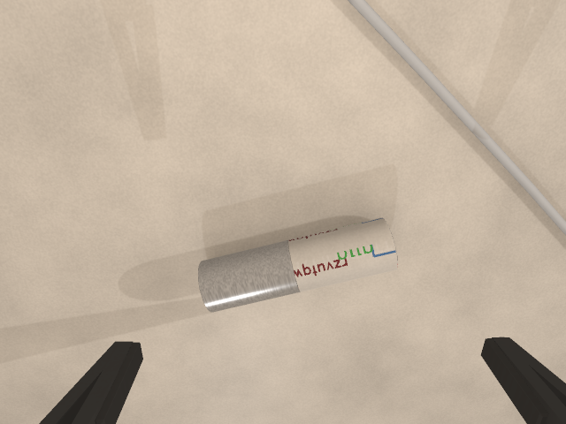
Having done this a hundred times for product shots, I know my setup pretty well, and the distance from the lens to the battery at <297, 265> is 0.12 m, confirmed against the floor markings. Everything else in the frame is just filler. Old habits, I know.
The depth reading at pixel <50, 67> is 0.11 m.
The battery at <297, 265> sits 0.12 m from the camera.
